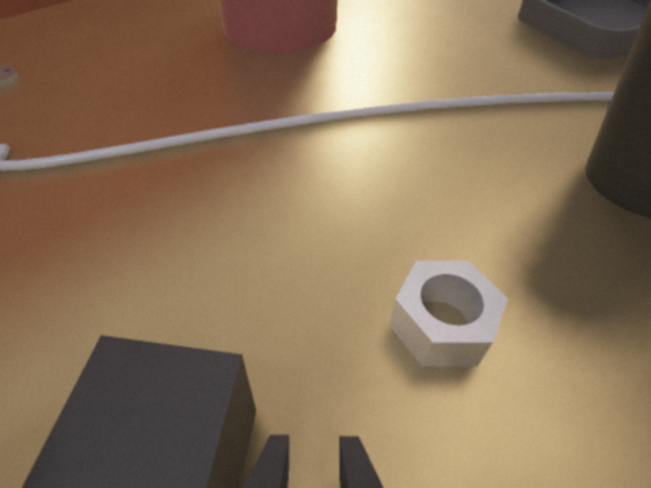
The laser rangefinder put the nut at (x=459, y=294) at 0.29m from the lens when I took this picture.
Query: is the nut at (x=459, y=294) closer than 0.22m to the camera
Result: nope
